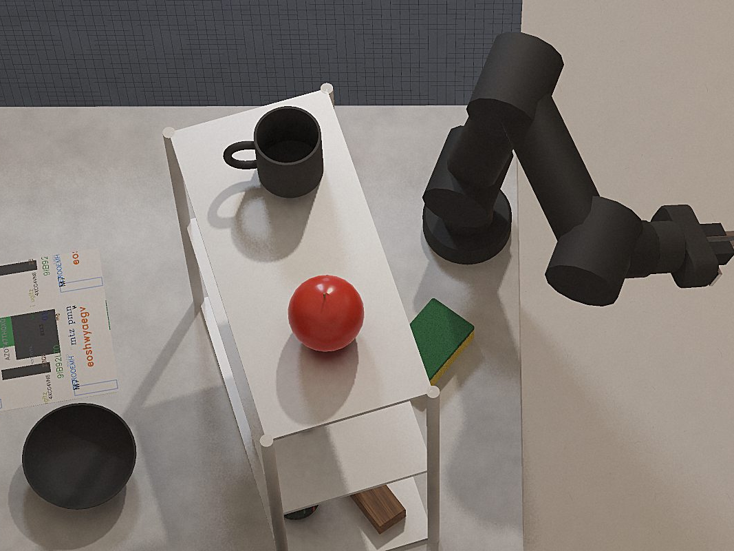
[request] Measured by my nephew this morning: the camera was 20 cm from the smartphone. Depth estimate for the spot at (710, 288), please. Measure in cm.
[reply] 453
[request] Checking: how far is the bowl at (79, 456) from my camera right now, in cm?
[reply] 341
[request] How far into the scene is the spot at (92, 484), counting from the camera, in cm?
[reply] 339
